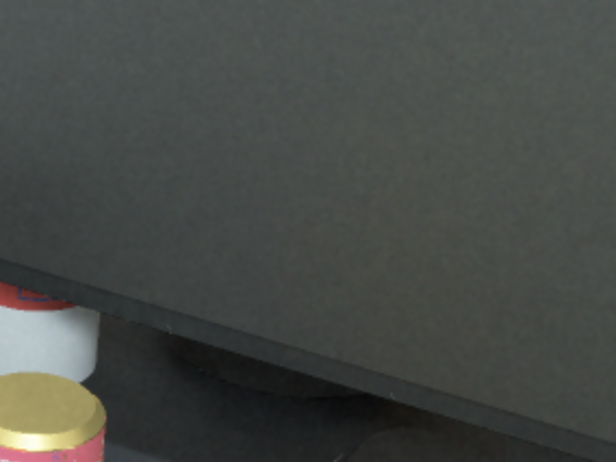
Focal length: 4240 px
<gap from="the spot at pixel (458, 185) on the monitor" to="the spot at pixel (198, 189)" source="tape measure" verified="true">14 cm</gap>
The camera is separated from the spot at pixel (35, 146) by 211 cm.
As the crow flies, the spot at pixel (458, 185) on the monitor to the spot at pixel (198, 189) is 14 cm.
